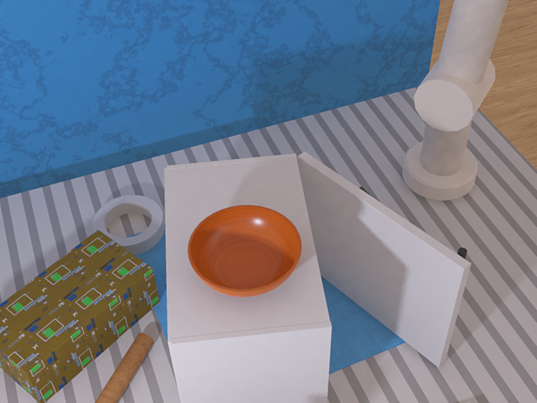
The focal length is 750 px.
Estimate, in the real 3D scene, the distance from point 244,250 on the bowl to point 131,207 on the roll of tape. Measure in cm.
39cm
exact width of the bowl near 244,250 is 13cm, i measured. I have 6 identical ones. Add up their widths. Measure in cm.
78cm
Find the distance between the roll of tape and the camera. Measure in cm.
124cm
